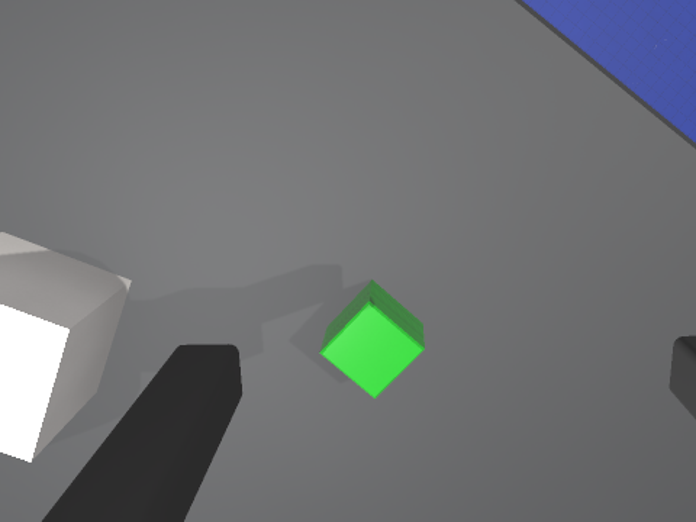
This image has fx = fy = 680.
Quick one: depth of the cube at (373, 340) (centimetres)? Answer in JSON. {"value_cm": 24.3}
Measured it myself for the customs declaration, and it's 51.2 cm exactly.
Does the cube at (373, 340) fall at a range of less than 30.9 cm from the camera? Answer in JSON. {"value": false}
